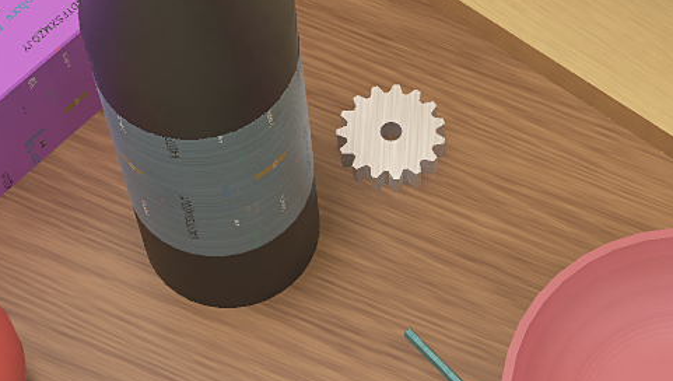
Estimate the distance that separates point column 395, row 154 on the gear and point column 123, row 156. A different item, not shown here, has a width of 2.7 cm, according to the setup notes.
It comes to 11.6 cm.

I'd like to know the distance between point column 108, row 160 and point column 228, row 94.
Looks like 15.6 cm.

